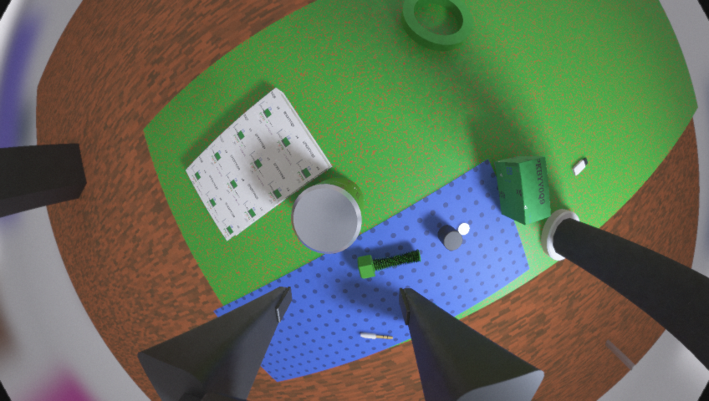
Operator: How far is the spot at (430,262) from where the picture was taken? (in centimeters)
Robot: 35.9 cm
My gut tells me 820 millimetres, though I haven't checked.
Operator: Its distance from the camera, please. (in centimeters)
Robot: 35.9 cm
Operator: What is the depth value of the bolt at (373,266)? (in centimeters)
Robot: 34 cm
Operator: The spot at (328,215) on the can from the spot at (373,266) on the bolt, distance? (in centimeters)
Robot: 13.3 cm
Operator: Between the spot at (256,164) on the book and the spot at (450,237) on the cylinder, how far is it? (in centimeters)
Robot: 28.5 cm
